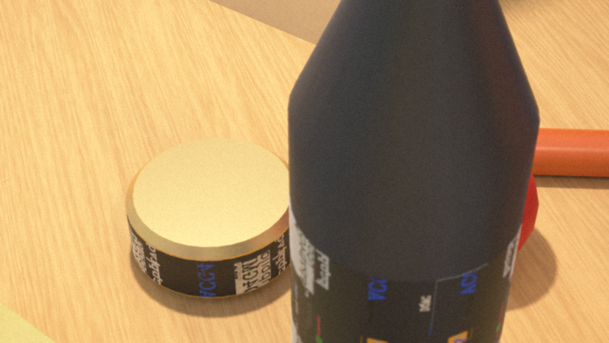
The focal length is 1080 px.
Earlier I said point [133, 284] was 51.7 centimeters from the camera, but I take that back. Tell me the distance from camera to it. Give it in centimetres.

52.3

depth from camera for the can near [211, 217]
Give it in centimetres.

50.6

